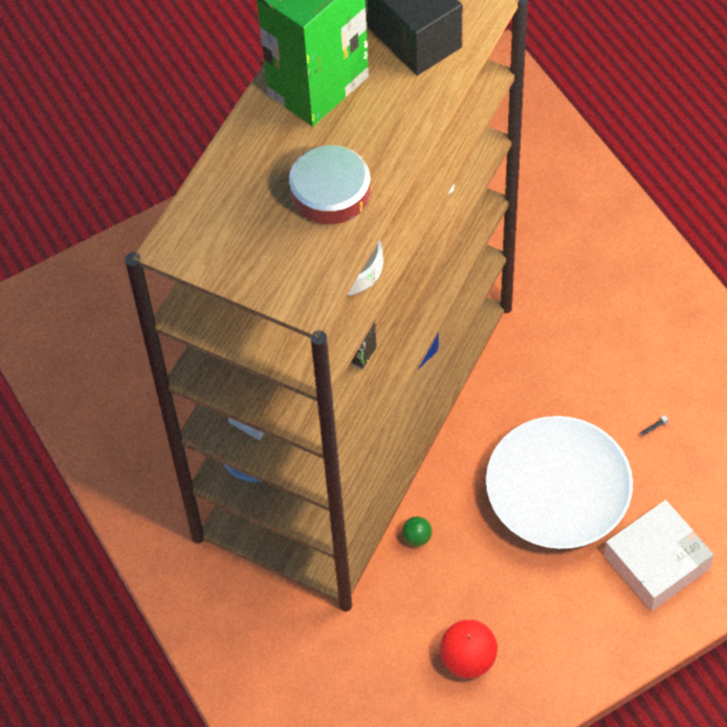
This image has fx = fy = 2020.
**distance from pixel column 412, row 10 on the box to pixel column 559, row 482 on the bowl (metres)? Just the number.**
0.8

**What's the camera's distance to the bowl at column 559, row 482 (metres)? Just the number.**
2.71

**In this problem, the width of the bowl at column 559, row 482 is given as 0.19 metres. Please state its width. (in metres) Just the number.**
0.19

